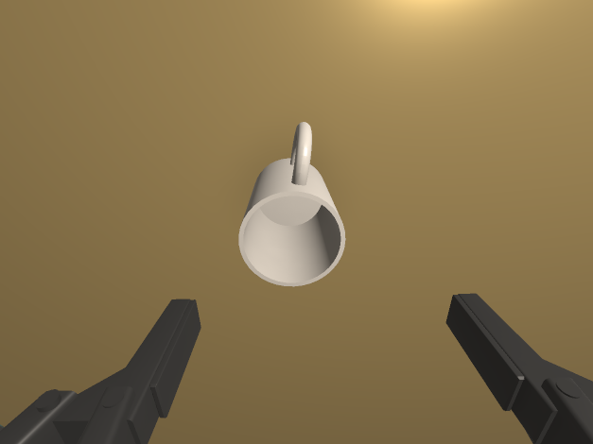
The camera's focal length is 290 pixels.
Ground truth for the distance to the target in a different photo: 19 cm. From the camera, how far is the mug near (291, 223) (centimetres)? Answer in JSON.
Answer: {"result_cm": 29.1}
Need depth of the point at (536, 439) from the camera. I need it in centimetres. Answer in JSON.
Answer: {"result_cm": 7.2}
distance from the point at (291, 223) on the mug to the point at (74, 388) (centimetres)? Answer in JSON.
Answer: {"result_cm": 36.1}
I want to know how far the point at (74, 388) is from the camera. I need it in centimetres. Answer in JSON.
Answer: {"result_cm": 37.6}
